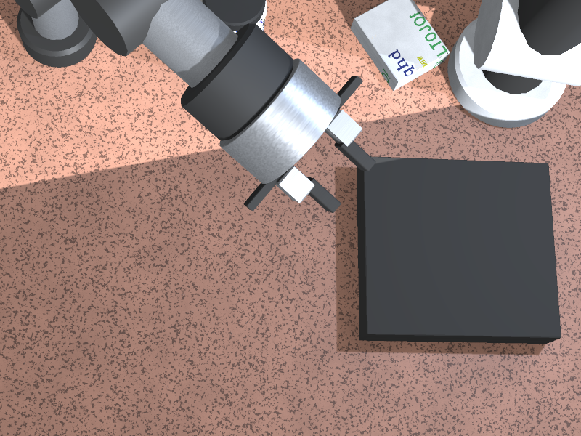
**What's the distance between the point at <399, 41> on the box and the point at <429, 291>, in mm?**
277

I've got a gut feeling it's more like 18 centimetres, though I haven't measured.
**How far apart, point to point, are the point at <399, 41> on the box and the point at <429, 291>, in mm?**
277

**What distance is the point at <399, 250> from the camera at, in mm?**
966

